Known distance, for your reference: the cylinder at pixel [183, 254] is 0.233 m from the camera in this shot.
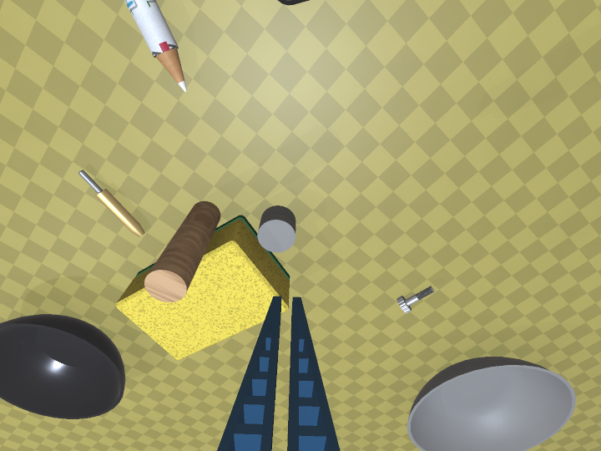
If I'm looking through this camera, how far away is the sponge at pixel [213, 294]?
about 0.297 m
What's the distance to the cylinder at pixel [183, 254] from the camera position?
0.233 m
